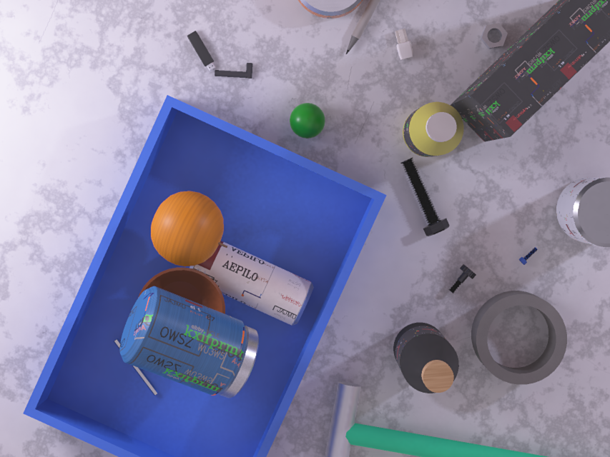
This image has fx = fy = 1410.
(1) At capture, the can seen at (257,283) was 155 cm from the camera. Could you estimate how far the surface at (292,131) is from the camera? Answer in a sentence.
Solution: The surface at (292,131) has a depth from the camera of 160 cm.
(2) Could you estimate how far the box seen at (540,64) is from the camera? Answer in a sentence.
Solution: Measured from the camera, the box seen at (540,64) is 139 cm away.
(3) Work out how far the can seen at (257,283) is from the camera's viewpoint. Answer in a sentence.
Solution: The camera sees the can seen at (257,283) at a depth of 155 cm.
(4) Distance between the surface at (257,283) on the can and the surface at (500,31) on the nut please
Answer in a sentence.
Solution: The distance from the surface at (257,283) on the can to the surface at (500,31) on the nut is 39 cm.
